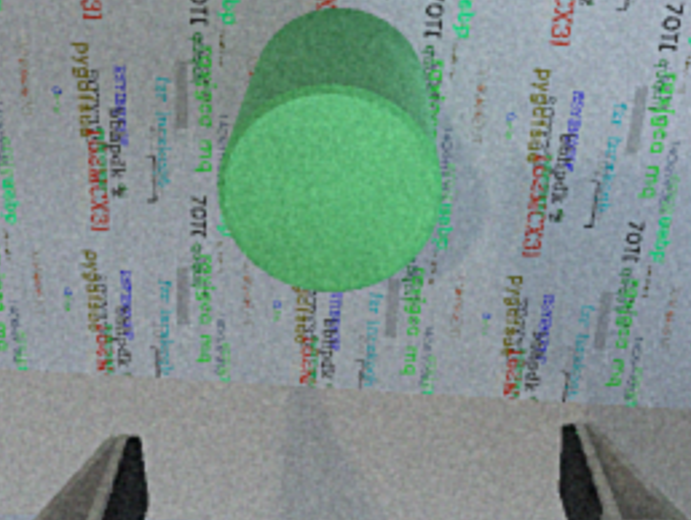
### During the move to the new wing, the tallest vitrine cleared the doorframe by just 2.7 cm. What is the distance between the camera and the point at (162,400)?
30.8 cm

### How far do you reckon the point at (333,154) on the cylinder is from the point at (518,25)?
7.4 cm

